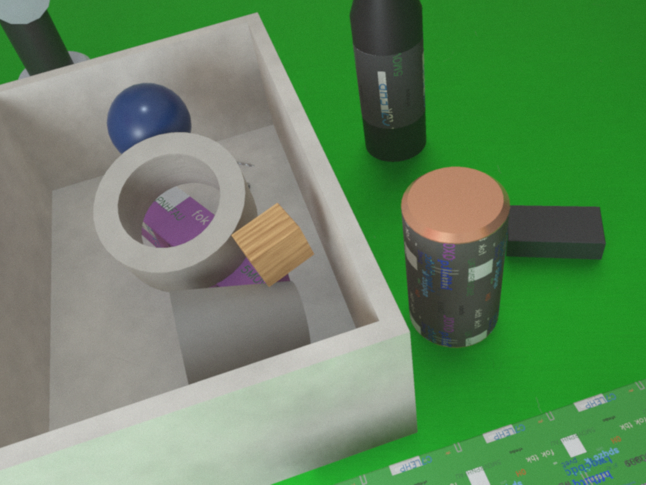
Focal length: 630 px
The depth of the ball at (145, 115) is 484 millimetres.
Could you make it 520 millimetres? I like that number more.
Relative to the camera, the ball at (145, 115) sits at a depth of 484 millimetres.
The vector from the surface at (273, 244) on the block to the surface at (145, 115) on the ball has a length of 163 millimetres.
